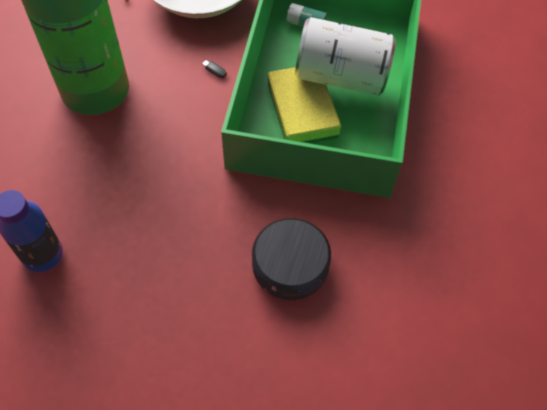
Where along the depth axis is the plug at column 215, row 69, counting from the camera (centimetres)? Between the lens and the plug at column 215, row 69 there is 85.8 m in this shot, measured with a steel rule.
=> 85.8 m can't be right. It looks like about 85.8 cm.
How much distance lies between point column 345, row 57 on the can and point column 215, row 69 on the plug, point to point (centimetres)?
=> 18.3 cm
